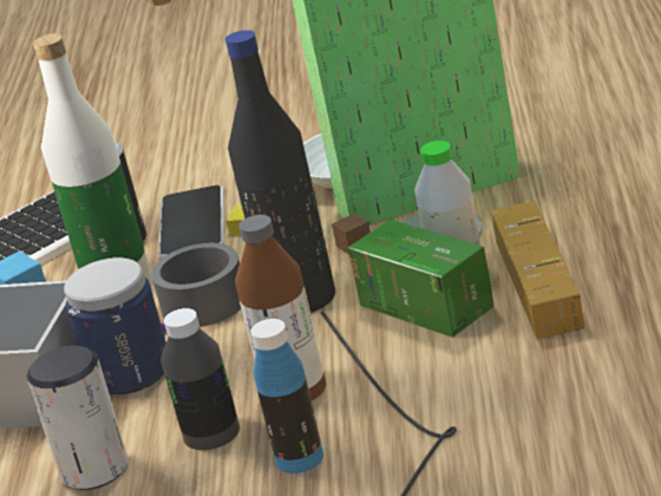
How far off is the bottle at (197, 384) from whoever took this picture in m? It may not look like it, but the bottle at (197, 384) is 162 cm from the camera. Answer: 1.62 m.
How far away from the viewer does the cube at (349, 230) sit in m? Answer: 1.92 m.
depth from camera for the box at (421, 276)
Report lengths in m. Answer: 1.73 m.
